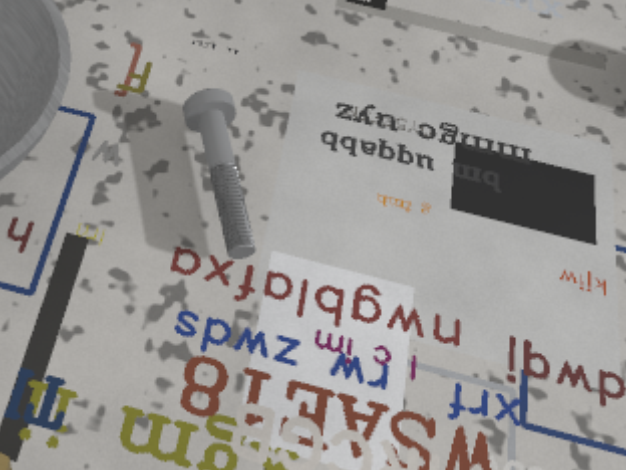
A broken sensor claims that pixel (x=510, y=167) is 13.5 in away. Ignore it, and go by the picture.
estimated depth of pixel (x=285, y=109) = 10.3 in
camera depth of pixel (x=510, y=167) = 10.7 in
